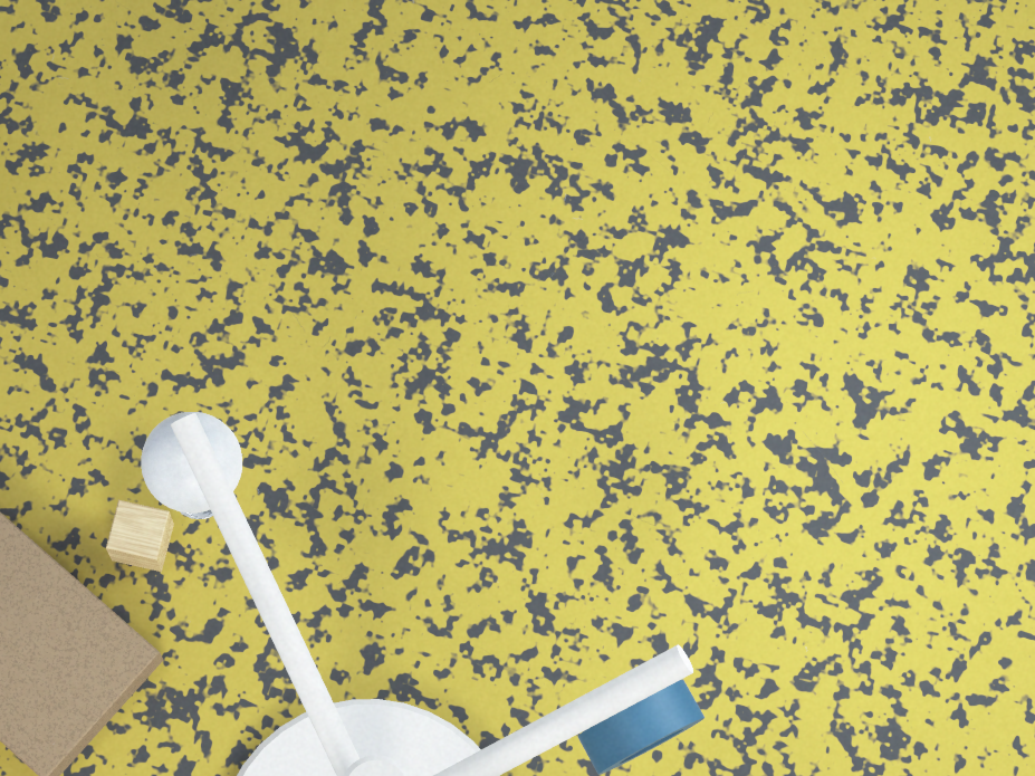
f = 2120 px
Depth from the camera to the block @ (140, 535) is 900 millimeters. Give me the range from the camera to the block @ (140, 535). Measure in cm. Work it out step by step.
Distance = 90.0 cm (given)
There's nothing to calculate: the depth is 90.0 cm.
